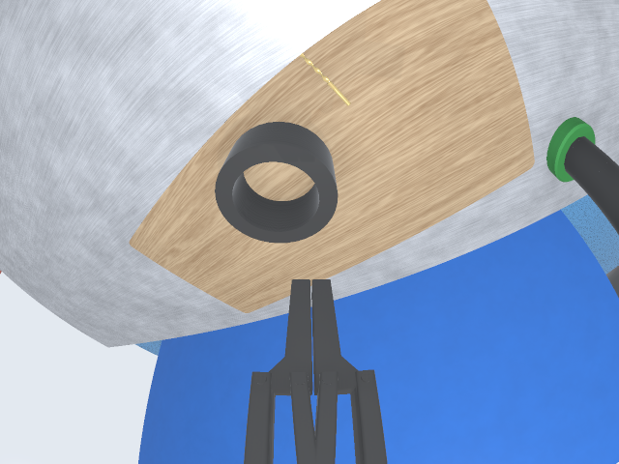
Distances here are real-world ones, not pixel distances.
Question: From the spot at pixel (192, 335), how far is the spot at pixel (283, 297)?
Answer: 78.6 centimetres.

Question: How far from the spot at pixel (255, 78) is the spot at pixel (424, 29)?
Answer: 14.9 centimetres.

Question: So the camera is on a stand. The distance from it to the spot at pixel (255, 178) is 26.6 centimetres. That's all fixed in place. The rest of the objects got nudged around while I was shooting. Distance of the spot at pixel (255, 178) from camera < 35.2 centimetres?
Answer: Yes.

